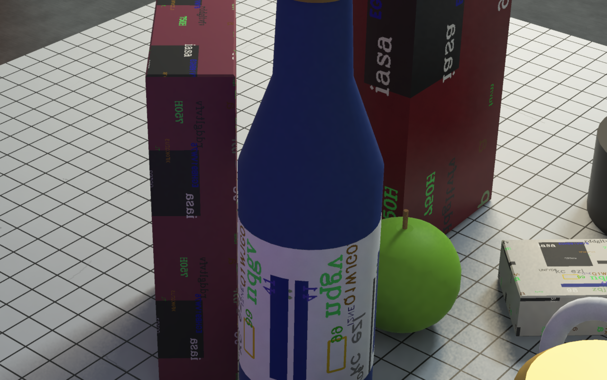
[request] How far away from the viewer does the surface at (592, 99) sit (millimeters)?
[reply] 913mm
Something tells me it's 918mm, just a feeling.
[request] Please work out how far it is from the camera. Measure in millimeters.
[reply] 913mm
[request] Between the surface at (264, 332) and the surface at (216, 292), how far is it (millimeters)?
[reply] 62mm
